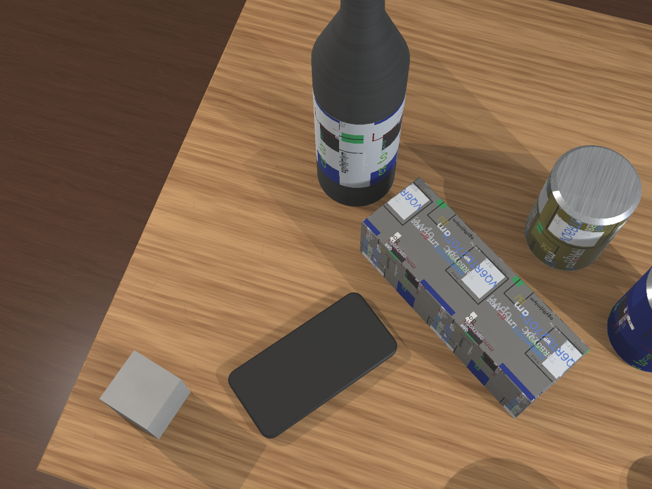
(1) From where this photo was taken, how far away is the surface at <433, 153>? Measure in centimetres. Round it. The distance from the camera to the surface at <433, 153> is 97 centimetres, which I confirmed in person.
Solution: 97 centimetres
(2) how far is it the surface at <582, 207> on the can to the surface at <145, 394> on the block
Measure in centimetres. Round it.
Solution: 47 centimetres
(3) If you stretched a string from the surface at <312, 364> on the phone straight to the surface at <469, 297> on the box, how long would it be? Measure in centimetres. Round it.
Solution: 18 centimetres
